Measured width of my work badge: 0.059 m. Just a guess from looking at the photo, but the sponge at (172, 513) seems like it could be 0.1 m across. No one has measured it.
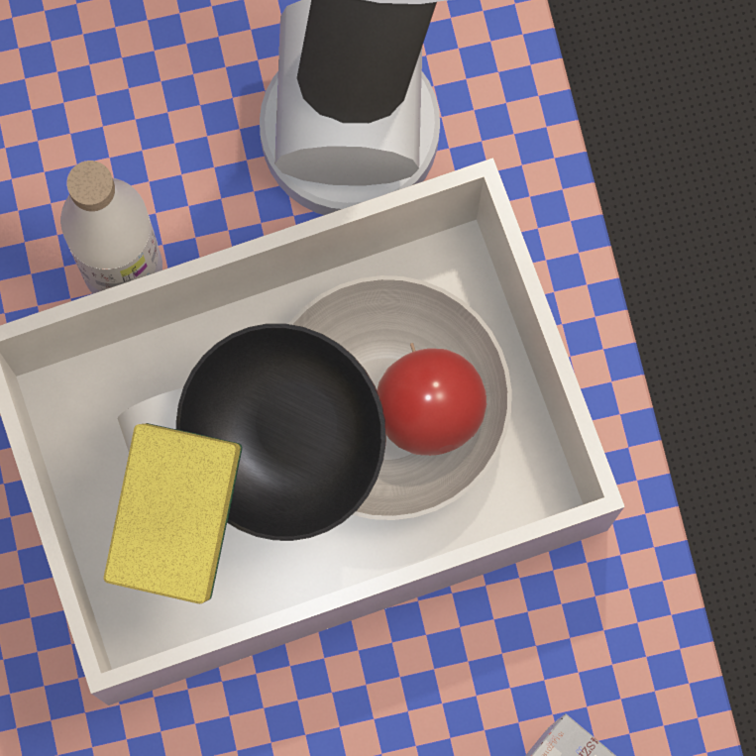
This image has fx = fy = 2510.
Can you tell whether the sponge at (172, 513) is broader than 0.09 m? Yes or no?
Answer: no
